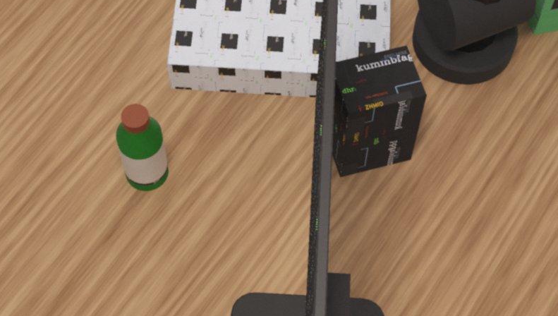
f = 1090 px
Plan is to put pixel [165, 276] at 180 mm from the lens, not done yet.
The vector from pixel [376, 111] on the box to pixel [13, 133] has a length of 449 mm.
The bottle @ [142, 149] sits 1192 mm from the camera.
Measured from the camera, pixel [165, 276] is 1226 mm away.
